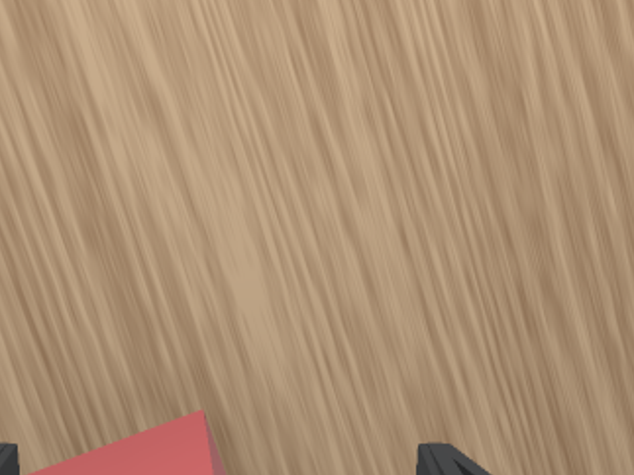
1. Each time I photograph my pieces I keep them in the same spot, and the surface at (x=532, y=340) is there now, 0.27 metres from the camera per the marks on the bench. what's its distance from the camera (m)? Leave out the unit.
0.27
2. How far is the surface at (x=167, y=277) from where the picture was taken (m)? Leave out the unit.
0.24
